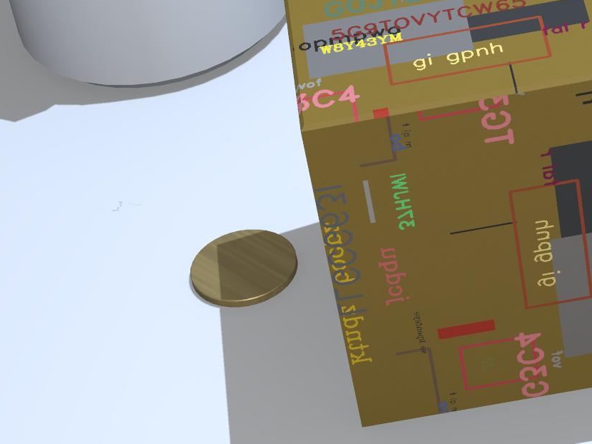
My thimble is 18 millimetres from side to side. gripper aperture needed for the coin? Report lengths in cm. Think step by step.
Distance ~ 53.9 cm
Edge pixels: (191, 278), (296, 257)
Apparent span = sqrt((296 - 191)**2 + (278 - 257)**2) = 107 px
Focal length ~ 2520 px
Real span = distance * apparent span / focal length = 53.9 * 107 / 2520 = 2.3 cm
